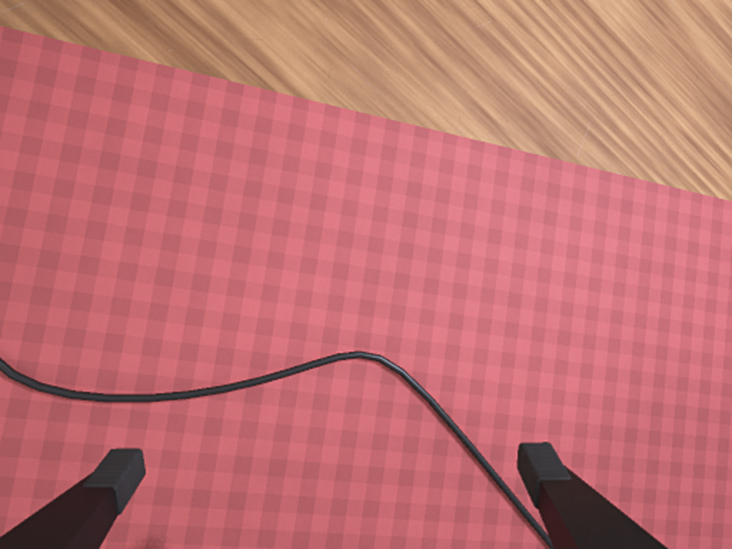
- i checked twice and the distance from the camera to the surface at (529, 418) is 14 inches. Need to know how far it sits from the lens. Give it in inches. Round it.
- Depth: 14 inches.
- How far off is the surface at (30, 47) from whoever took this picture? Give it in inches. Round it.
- That's 12 inches.
